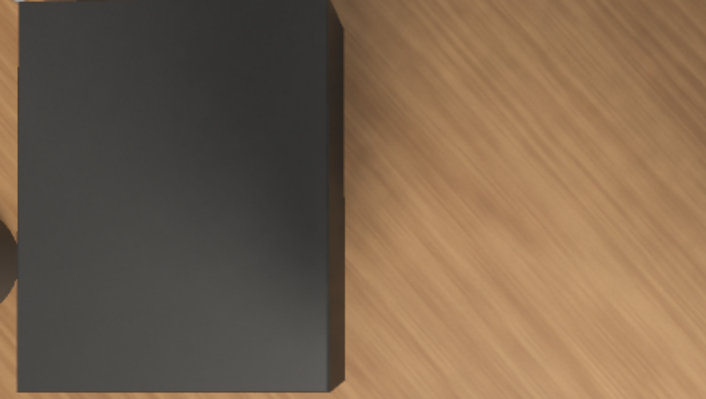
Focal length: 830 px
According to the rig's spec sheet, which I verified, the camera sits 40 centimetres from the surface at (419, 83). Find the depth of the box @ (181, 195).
Approximately 35.8 centimetres

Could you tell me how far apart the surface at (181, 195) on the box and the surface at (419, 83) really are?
Approximately 12.4 centimetres

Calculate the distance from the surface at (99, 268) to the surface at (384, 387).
Approximately 13.7 centimetres

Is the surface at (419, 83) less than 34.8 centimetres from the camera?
No

